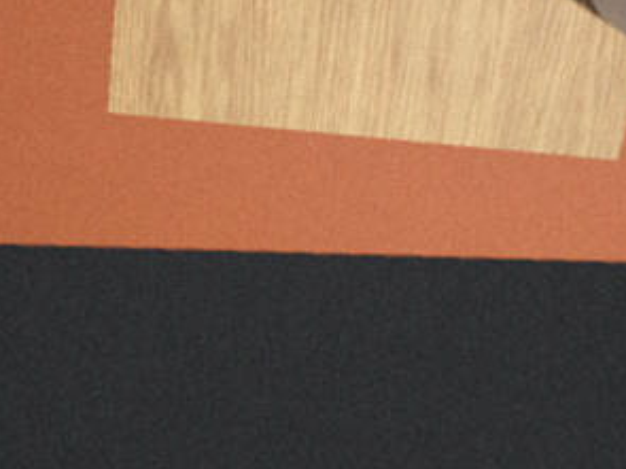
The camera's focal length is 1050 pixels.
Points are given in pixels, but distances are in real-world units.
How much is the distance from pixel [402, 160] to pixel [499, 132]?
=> 4.6 centimetres
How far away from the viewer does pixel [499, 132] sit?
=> 49.2 centimetres
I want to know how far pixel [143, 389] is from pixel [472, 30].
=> 95.6 centimetres
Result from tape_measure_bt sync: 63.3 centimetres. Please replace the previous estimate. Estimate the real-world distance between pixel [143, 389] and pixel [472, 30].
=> 63.3 centimetres
